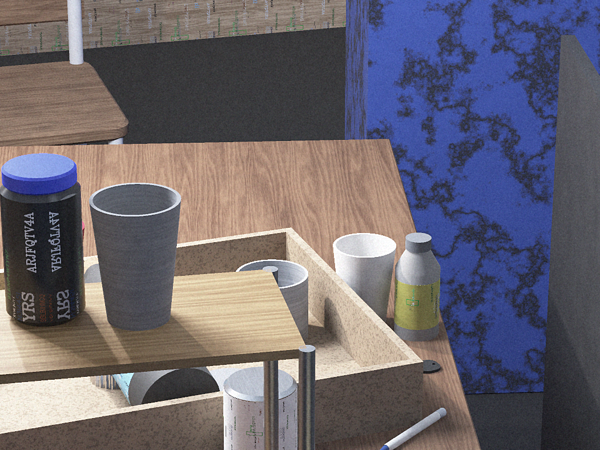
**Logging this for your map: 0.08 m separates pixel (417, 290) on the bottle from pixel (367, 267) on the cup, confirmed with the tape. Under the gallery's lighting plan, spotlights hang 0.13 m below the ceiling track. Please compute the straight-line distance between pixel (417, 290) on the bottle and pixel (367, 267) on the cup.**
According to the information above, 0.08 m.

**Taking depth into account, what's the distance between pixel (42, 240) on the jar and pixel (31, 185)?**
It comes to 0.06 m.

